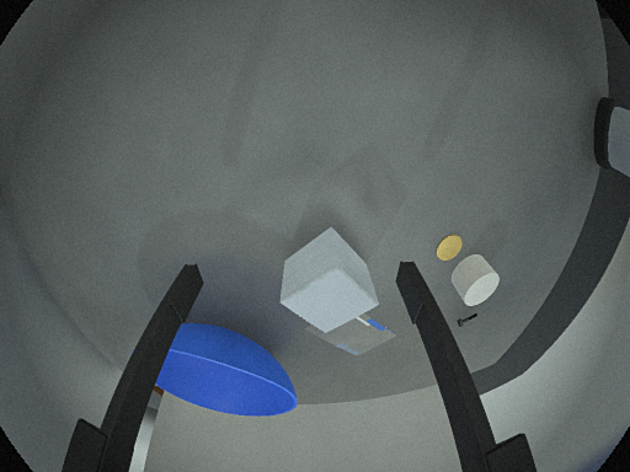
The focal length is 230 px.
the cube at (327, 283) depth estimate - 11.8 centimeters.
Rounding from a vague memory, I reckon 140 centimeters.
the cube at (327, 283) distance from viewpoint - 11.8 centimeters.
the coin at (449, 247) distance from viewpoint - 15.8 centimeters.
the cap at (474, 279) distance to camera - 14.9 centimeters.
